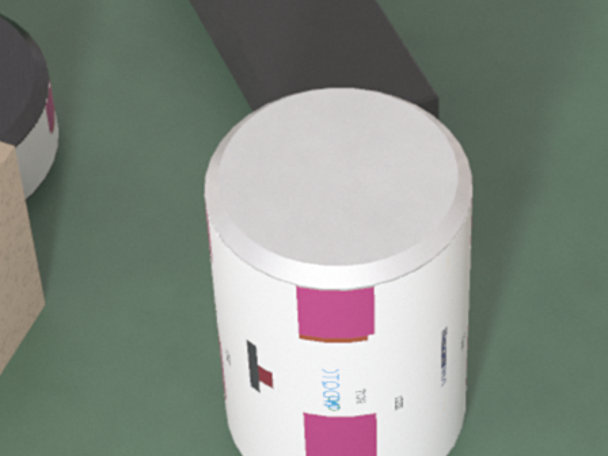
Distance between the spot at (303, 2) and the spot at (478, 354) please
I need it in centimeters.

14.7 cm

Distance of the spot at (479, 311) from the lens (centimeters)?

75.5 cm

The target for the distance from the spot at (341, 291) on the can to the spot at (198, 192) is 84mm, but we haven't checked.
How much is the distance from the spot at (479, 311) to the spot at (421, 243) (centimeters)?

12.9 cm

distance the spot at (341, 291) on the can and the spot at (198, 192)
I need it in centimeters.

17.4 cm

